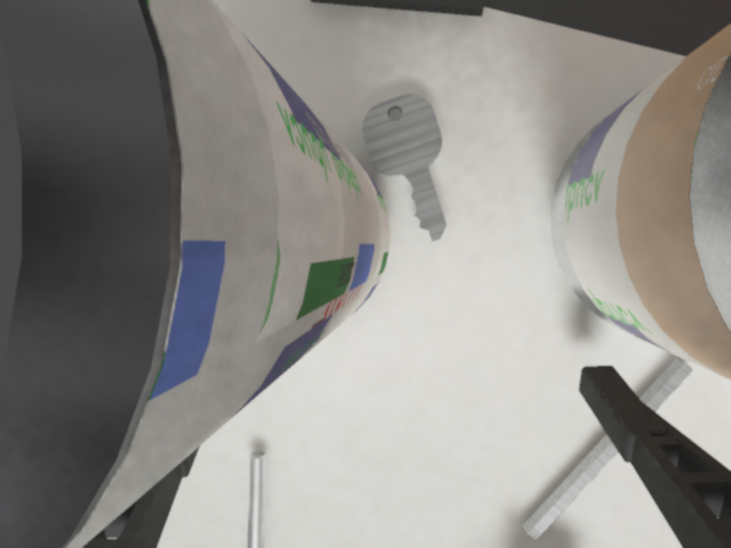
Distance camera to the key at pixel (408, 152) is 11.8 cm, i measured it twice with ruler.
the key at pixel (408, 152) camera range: 11.8 cm
